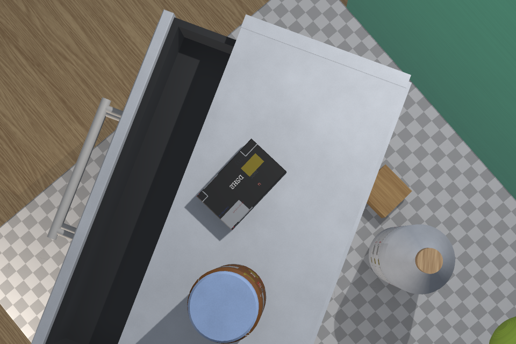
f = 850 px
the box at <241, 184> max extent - 82 millimetres
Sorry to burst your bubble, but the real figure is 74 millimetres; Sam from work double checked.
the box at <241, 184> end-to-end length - 74 millimetres
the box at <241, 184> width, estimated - 46 millimetres
